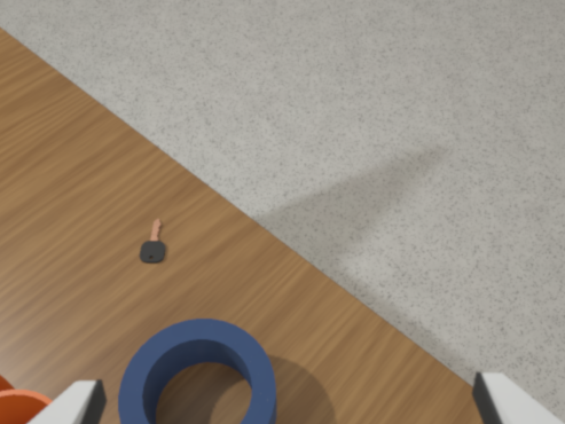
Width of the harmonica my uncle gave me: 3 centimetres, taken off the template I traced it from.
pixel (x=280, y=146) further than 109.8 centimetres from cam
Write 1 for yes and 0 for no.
1

